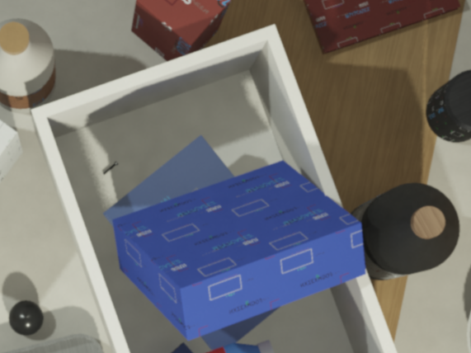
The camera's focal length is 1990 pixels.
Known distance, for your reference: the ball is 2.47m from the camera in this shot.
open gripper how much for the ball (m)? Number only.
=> 0.04
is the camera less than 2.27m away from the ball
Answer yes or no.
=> No
